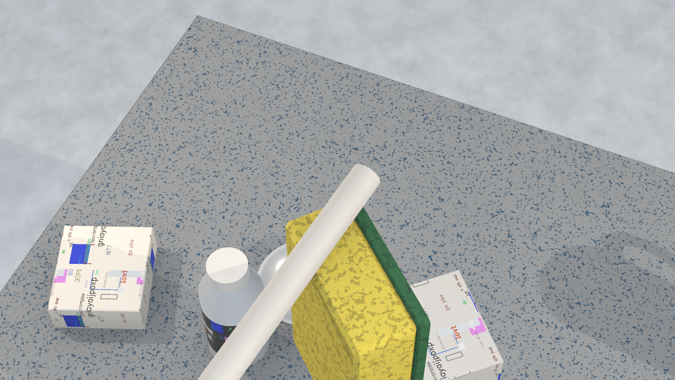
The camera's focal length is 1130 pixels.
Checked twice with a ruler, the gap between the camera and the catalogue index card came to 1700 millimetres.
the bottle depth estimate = 804 millimetres
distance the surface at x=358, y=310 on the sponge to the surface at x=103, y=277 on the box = 468 millimetres
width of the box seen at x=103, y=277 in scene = 76 millimetres
